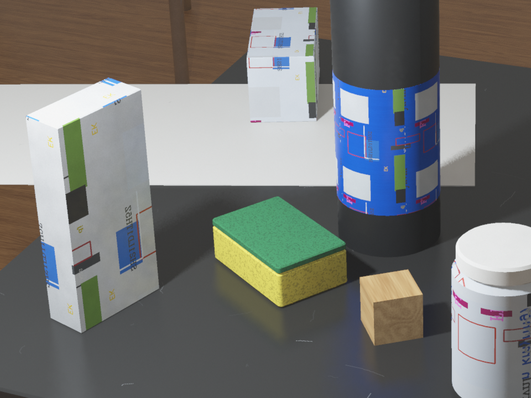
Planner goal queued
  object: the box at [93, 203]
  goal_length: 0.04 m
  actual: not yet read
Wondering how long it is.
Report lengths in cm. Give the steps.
Depth ≈ 144.9 cm
Edges: (81, 90), (109, 316)
Apparent size = √((109 - 81)² + (316 - 90)²) = 228 px
Focal length ≈ 1840 px
Physical size = depth × apparent size / focal length = 144.9 × 228 / 1840 = 18.0 cm
